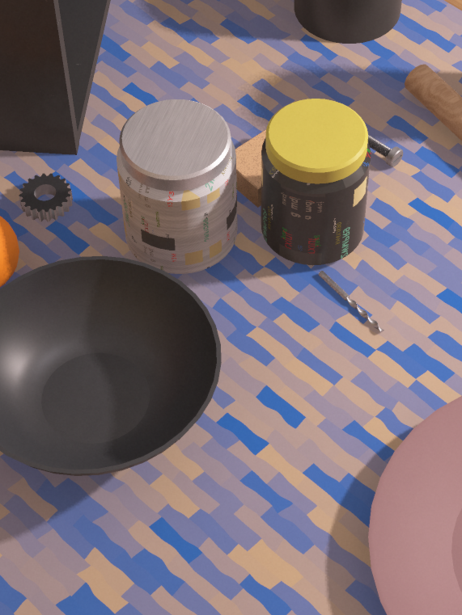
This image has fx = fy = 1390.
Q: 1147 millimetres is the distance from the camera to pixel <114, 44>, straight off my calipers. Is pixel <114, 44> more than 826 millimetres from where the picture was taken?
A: Yes
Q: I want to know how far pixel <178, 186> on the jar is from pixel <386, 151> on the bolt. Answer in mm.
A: ~206 millimetres
